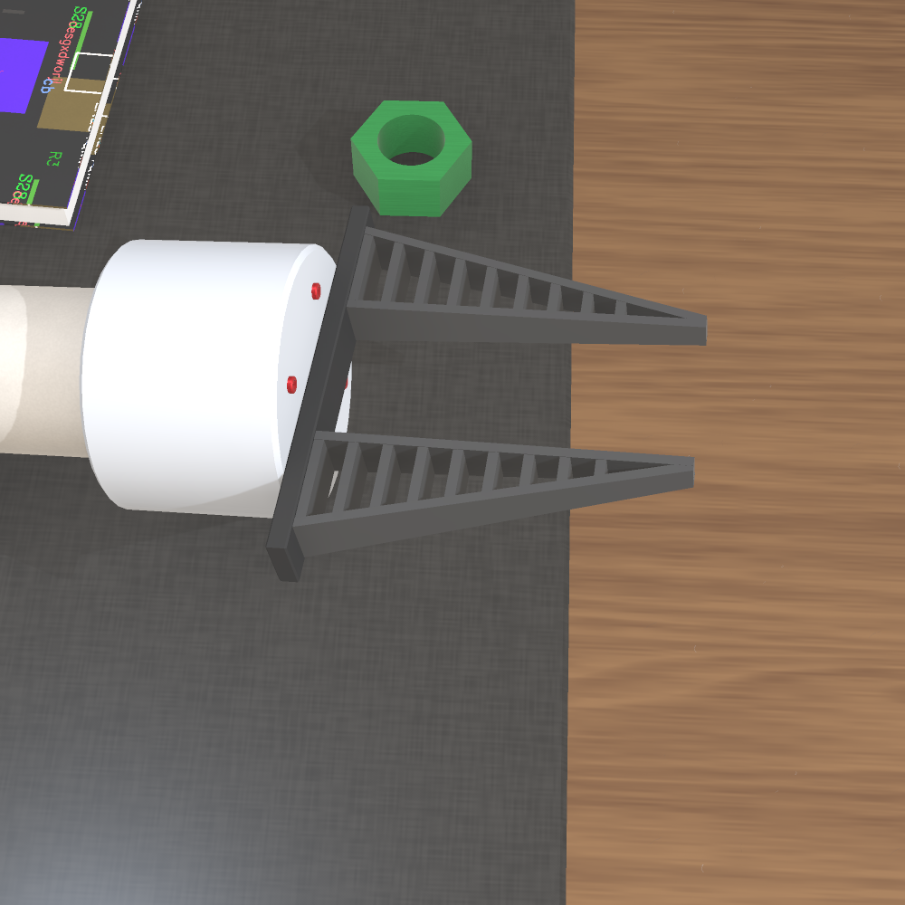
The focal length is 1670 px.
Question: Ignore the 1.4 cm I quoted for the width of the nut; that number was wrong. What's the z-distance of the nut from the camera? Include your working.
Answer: Physical span ~ 4.4 cm
Endpoints: (352, 158), (471, 158)
Apparent span = 471 - 352 = 119 px
Distance = focal length * physical span / apparent span = 1670 * 4.4 / 119 = 61.7 cm
